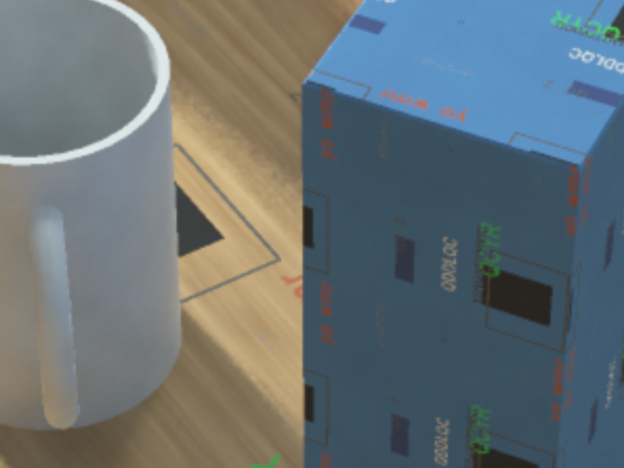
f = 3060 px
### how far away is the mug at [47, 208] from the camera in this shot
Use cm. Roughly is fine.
86

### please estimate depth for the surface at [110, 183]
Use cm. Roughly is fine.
87

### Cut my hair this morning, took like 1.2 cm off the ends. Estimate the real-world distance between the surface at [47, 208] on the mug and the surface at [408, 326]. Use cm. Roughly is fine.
14

